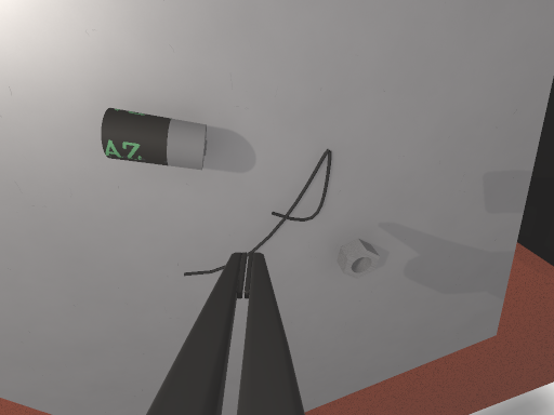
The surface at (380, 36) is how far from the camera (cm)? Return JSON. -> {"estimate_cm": 18.6}
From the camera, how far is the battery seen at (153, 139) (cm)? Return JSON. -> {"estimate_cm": 16.4}
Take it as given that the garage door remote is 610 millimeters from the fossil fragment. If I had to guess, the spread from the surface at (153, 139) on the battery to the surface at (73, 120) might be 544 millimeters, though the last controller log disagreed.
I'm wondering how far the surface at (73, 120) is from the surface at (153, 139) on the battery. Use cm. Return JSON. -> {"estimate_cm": 6.6}
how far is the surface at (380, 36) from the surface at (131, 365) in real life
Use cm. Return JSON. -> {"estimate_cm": 45.4}
